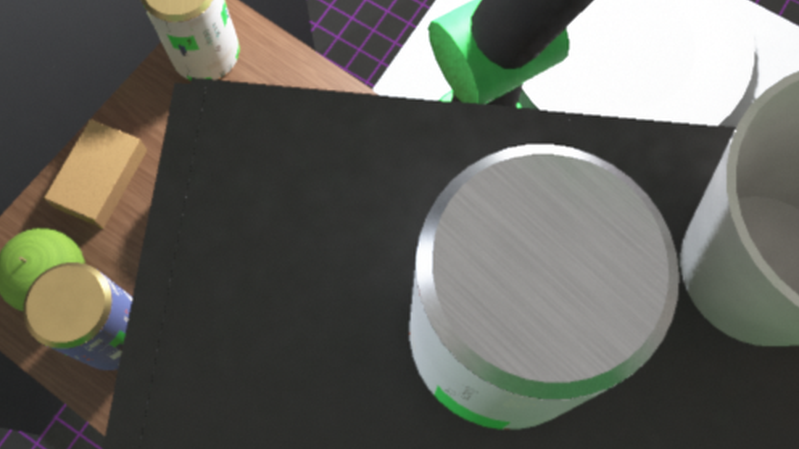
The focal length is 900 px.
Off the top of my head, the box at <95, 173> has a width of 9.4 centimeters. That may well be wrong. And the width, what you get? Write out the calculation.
Distance ≈ 80.8 cm
Opposite edges: (68, 157), (125, 188)
Apparent size = √((125 - 68)² + (188 - 157)²) = 65 px
Actual size = distance · apparent size / focal length = 80.8 · 65 / 900 = 5.8 cm
